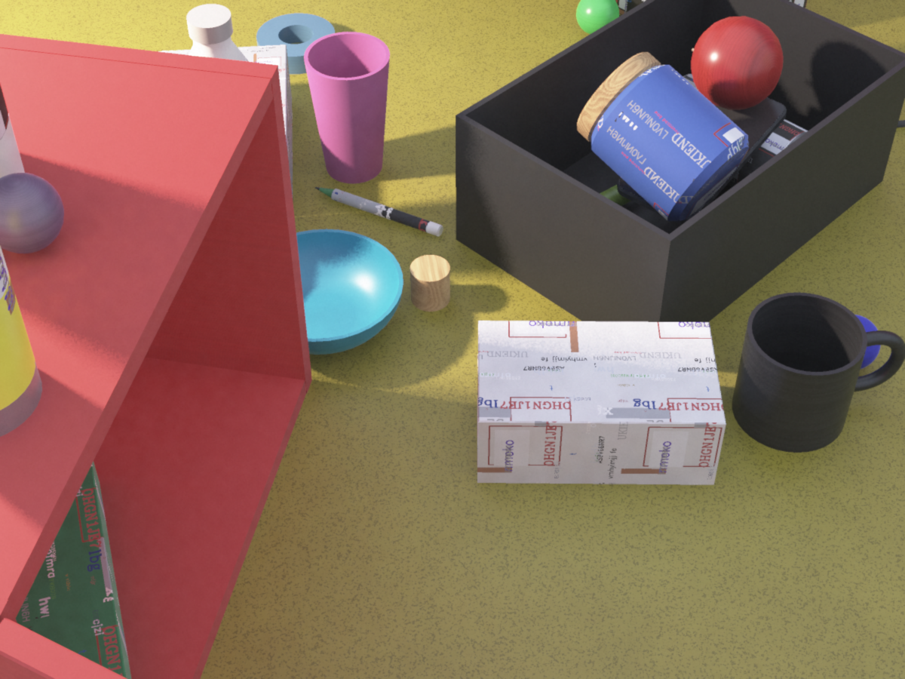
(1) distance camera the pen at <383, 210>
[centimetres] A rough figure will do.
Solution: 113 cm
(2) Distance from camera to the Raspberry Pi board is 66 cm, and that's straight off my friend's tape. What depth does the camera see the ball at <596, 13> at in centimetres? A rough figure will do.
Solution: 129 cm
